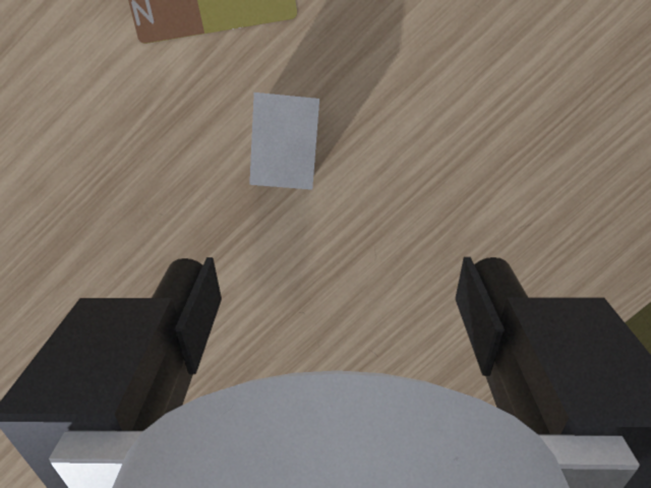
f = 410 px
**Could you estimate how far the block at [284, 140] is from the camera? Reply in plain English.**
7.6 in from the camera.

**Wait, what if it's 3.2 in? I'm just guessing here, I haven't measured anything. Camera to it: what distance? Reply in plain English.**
Maybe 7.6 in.

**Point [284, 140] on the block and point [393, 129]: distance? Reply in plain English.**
Approximately 3.1 in.

